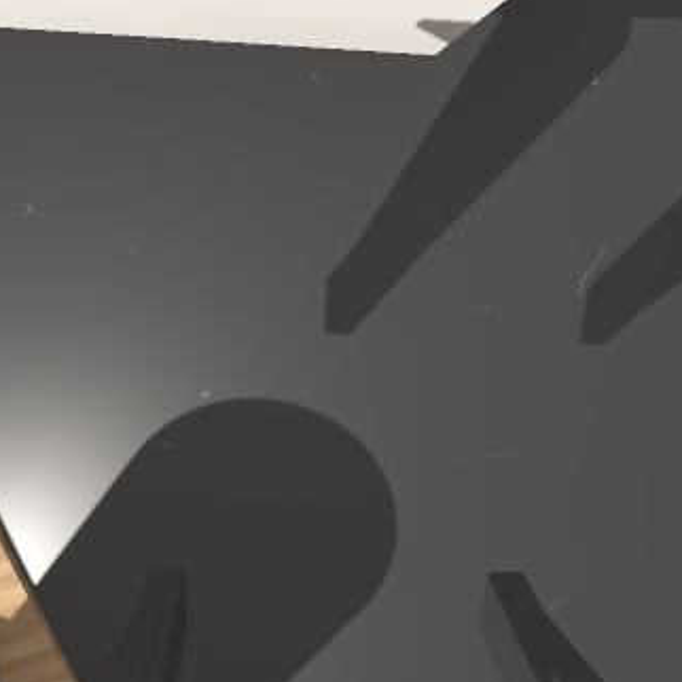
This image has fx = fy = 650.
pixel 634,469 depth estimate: 0.16 meters.
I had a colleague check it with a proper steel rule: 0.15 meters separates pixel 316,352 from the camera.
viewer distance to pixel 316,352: 0.15 meters.
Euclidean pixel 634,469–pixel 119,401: 0.12 meters.
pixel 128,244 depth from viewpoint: 0.14 meters.
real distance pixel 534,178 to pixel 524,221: 0.01 meters.
